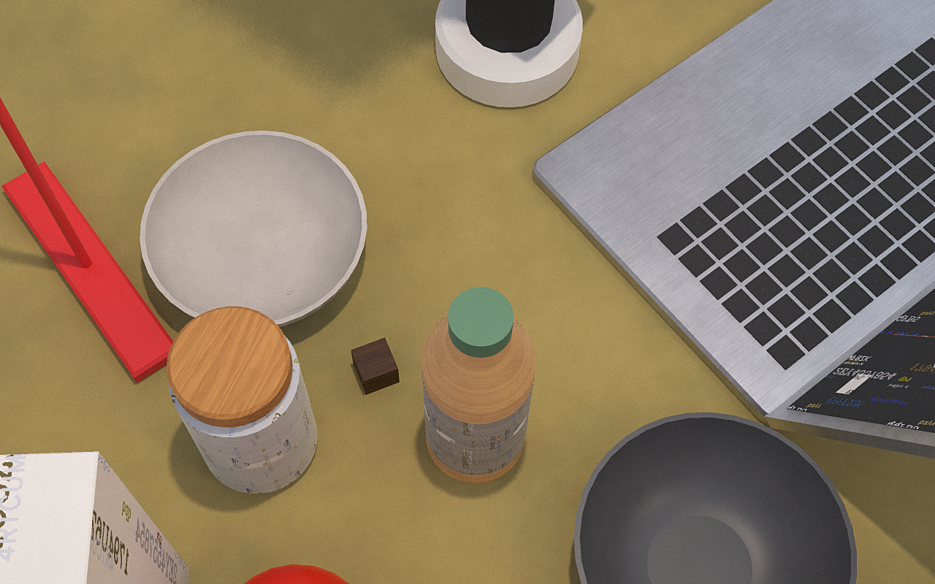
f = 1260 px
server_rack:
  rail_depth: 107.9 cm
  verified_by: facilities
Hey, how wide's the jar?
I'd say 6.2 cm.
